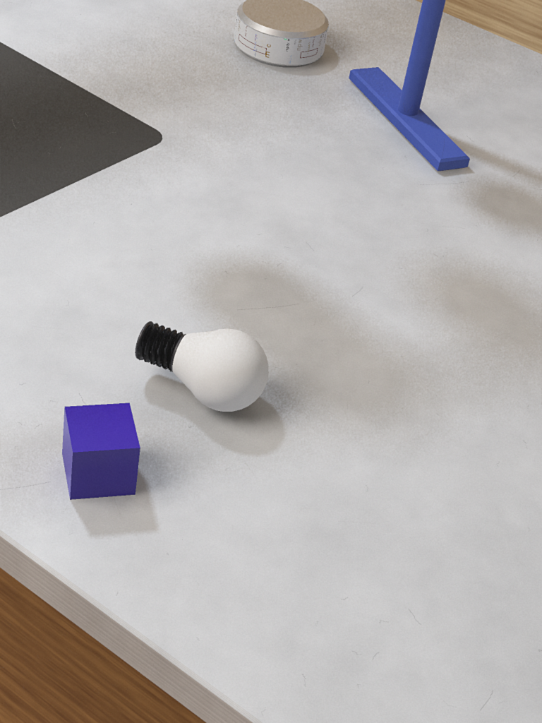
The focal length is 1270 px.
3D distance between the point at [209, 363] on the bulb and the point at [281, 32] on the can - 0.48 m
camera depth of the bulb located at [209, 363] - 0.75 m
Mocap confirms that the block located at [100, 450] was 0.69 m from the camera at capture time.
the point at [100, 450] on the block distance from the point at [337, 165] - 0.43 m
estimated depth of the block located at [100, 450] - 0.69 m
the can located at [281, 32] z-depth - 1.13 m
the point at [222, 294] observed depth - 0.88 m
